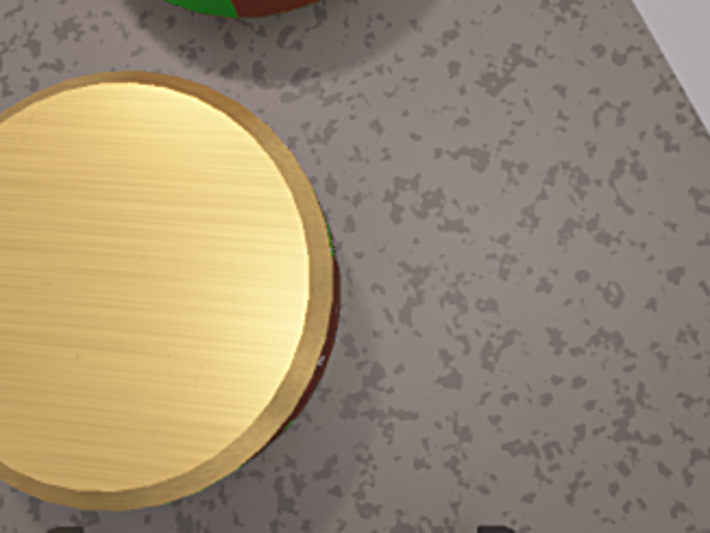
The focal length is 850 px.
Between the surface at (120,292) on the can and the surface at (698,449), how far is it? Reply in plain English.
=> The distance from the surface at (120,292) on the can to the surface at (698,449) is 12.1 cm.
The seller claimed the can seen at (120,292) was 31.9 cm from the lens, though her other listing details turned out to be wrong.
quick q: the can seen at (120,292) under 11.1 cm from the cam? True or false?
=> False
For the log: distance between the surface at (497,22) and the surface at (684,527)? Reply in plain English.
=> From the surface at (497,22) to the surface at (684,527) it is 11.4 cm.
